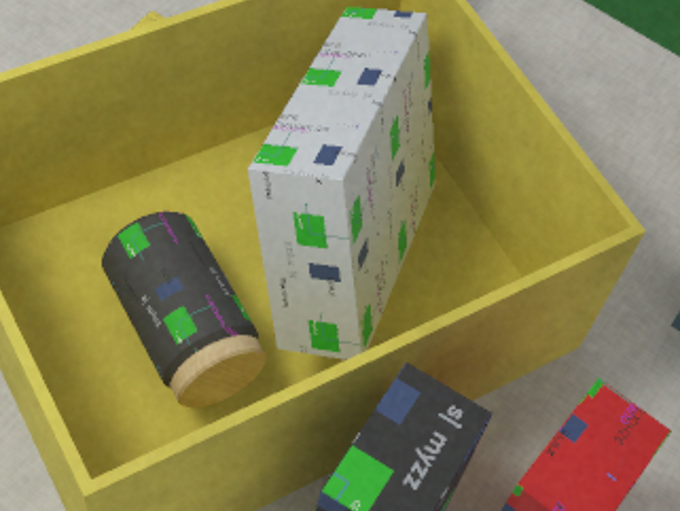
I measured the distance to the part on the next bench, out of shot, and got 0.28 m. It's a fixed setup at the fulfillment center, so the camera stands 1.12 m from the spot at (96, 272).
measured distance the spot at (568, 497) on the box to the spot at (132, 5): 0.71 m
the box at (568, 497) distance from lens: 0.86 m
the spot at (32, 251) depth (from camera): 1.12 m
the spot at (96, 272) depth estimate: 1.12 m
